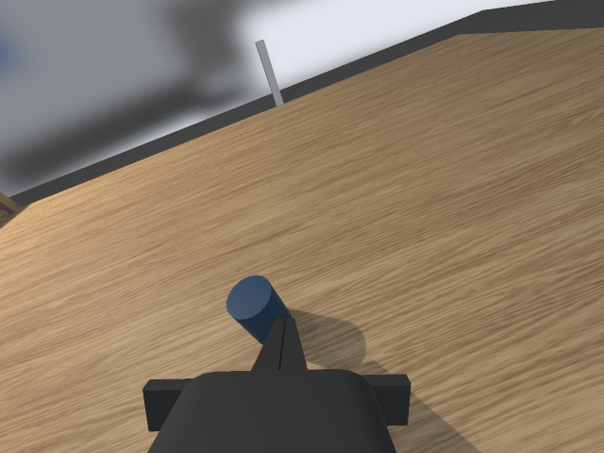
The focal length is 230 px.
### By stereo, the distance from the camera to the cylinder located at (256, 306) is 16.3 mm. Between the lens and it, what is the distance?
16.3 mm can't be right. It looks like about 16.3 cm.

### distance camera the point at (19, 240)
54.2 cm

